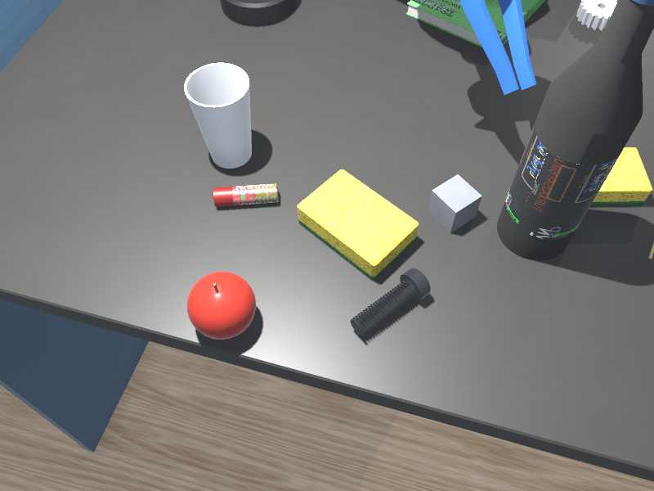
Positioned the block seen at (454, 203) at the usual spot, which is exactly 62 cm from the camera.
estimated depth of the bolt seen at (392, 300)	57.4 cm
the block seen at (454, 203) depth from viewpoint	62 cm
